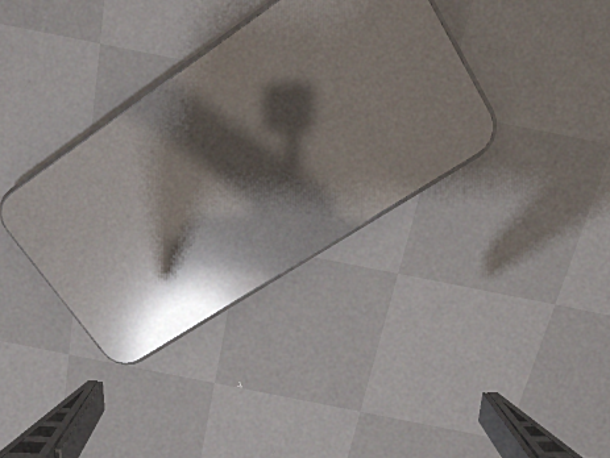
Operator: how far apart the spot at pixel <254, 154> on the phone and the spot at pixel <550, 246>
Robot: ~0.108 meters
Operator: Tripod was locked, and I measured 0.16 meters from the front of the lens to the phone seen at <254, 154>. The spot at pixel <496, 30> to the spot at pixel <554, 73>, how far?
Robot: ~0.024 meters
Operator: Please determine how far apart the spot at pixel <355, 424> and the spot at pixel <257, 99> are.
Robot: ~0.129 meters
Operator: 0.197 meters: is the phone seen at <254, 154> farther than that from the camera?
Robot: no
